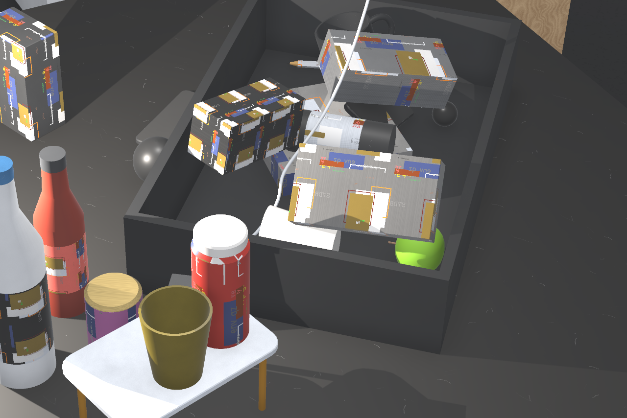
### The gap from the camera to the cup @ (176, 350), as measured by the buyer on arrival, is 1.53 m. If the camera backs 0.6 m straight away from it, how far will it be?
2.13 m.

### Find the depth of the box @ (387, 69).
2.03 m.

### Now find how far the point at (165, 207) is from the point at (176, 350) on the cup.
0.4 m.

